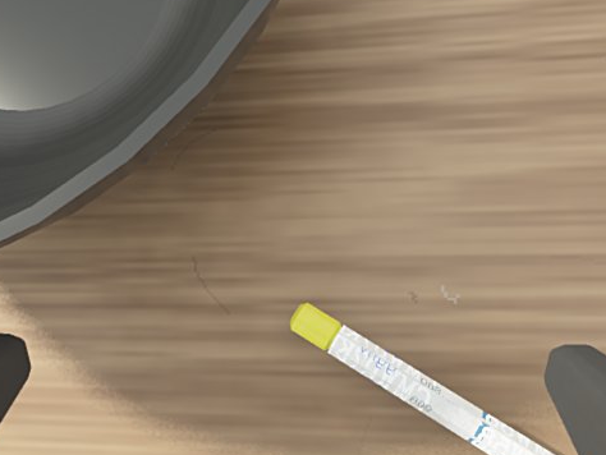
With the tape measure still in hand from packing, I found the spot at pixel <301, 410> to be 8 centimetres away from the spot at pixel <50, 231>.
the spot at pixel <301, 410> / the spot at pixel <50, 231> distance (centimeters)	8
